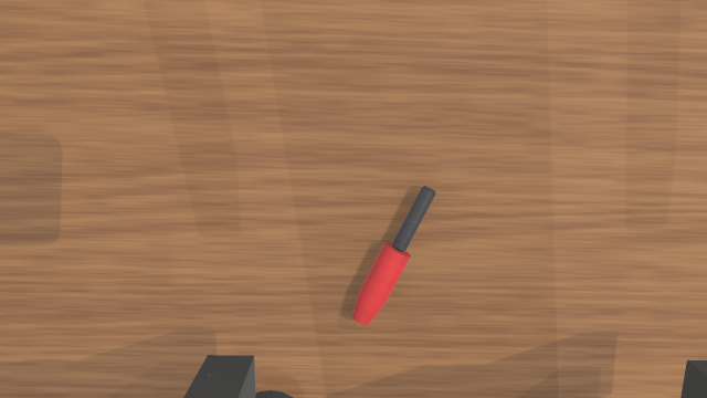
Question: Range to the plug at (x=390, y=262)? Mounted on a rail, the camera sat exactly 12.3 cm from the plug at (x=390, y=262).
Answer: 12.3 cm

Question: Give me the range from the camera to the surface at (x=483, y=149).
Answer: ~12.6 cm

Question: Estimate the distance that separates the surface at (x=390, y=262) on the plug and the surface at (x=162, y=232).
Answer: ~6.1 cm

